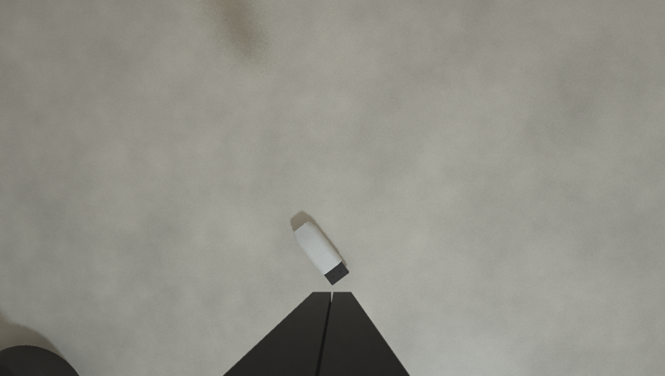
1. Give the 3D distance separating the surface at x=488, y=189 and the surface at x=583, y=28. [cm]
11.2 centimeters.
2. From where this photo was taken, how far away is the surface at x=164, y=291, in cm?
24.5 centimeters.
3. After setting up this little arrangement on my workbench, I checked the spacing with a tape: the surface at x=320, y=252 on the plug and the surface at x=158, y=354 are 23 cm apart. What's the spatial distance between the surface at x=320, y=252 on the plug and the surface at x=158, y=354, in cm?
23 centimeters.
